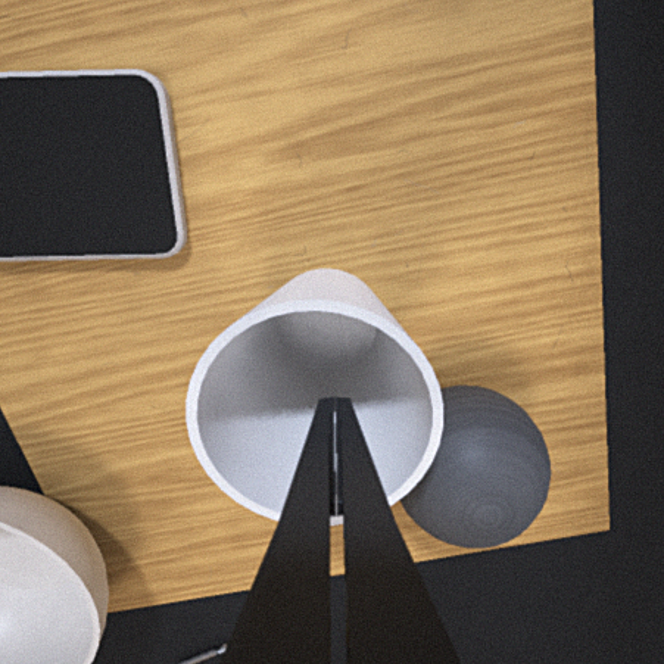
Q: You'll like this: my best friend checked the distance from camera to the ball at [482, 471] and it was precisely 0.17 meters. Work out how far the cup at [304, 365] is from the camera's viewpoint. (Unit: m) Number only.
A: 0.221
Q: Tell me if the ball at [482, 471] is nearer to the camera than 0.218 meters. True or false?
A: true
